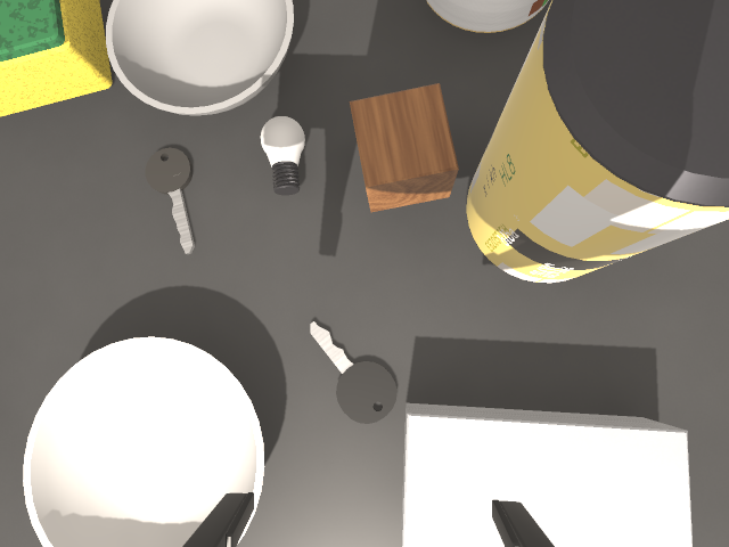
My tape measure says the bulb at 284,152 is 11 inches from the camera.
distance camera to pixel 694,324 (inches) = 10.6
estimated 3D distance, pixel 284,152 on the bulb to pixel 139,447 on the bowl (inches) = 7.6
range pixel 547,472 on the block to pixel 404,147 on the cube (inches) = 6.9
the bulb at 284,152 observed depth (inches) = 11
